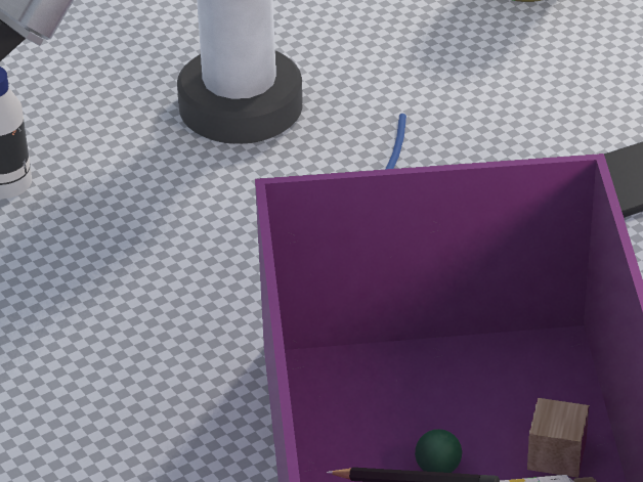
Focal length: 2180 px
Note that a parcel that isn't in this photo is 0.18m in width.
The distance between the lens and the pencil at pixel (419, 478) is 1.5m.
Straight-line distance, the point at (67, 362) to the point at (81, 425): 0.07m.
